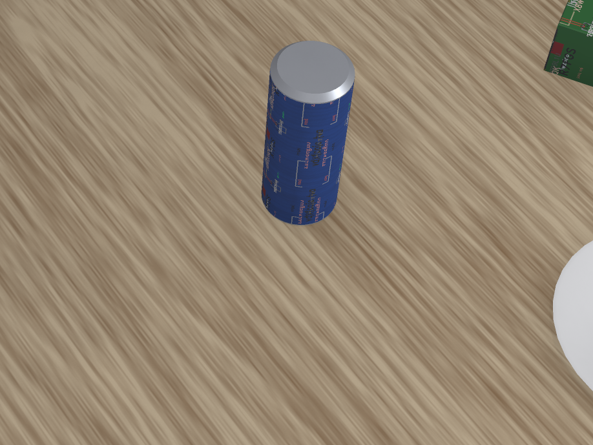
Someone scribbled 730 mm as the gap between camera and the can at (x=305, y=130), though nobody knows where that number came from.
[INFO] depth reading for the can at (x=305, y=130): 799 mm
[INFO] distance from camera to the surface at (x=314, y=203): 861 mm
